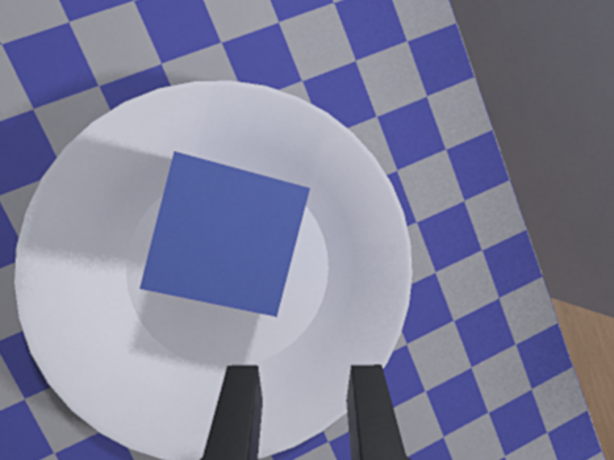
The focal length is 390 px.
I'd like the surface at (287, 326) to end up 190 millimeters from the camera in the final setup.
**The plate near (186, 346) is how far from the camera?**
207 millimeters

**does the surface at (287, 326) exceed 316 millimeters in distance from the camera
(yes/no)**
No

